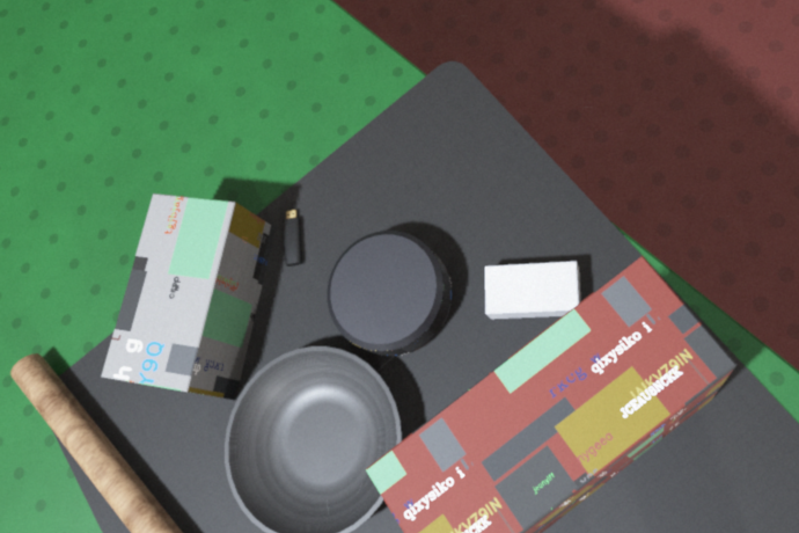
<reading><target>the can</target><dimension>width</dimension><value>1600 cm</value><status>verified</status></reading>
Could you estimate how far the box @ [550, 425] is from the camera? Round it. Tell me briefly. About 38 cm from the camera.
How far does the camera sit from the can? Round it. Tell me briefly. 58 cm, roughly.
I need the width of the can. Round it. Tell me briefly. Roughly 9 cm. The 1600 cm figure must have the wrong number or unit.
